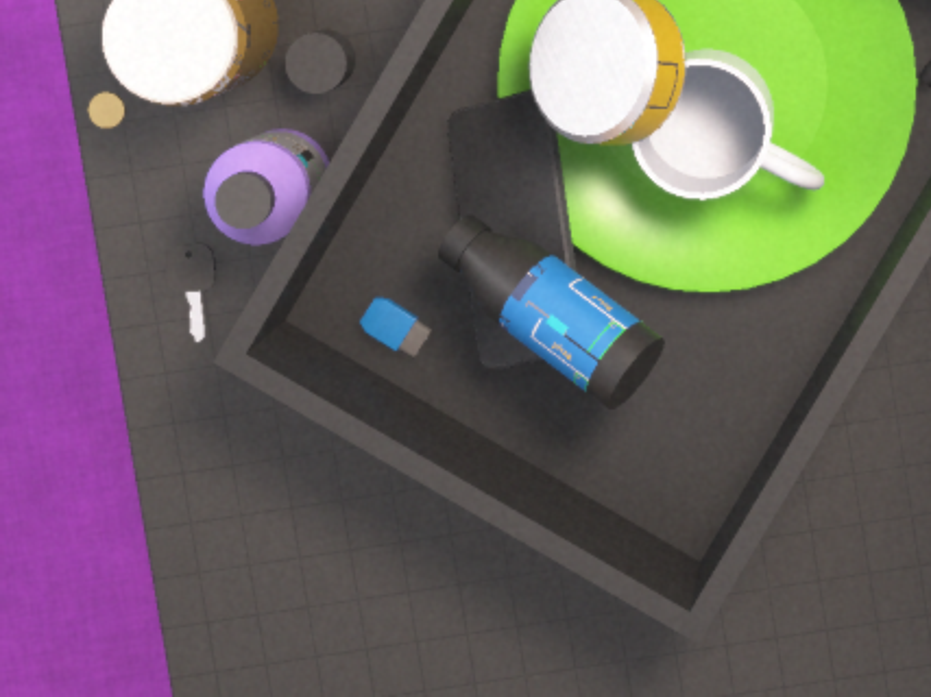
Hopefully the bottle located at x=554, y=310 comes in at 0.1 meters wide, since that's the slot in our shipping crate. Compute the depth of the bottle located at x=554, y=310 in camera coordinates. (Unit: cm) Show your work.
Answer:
Actual size ≈ 4.8 cm
Opposite edges: (519, 341), (573, 270)
Size in pixels = sqrt((573 - 519)^2 + (341 - 270)^2) = 89 px
Focal length ≈ 3120 px
Distance = focal length * actual size / size in pixels = 3120 * 4.8 / 89 = 168.3 cm
